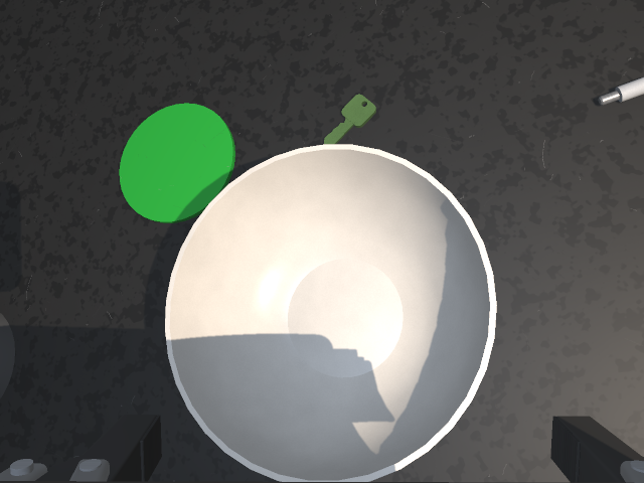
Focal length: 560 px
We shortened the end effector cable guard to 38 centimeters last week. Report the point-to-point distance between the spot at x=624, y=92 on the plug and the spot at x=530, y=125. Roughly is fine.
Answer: 5 centimeters
